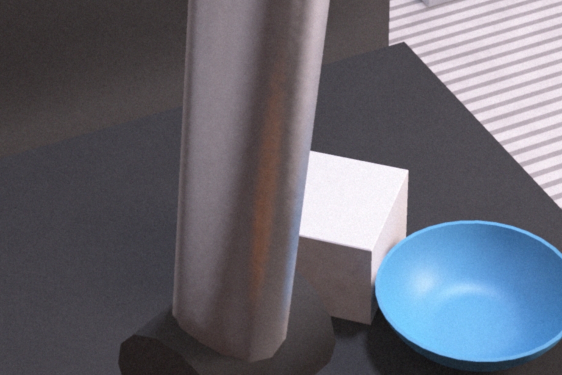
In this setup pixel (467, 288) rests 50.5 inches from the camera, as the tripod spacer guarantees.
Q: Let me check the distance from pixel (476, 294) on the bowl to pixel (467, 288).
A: 0.4 inches.
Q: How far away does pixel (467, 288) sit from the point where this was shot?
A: 50.5 inches.
